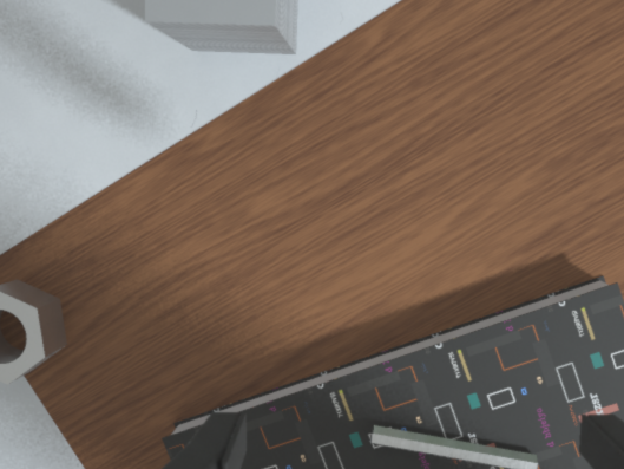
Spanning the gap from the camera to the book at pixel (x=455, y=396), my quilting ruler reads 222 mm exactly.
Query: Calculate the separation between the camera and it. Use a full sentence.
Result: Relative to the camera, the book at pixel (x=455, y=396) sits at a depth of 222 mm.
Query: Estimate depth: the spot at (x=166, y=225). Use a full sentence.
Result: In camera coordinates, the spot at (x=166, y=225) has a depth of 241 mm.
